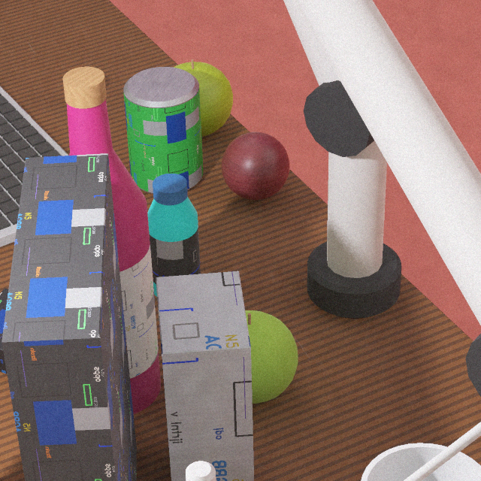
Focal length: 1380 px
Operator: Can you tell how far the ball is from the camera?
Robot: I'd estimate 132.1 centimetres.
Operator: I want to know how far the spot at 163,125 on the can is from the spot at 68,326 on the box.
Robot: About 56.2 centimetres apart.
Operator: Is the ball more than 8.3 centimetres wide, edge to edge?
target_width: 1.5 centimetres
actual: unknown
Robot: No.
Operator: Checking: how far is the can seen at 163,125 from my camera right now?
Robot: Its depth is about 132.9 centimetres.
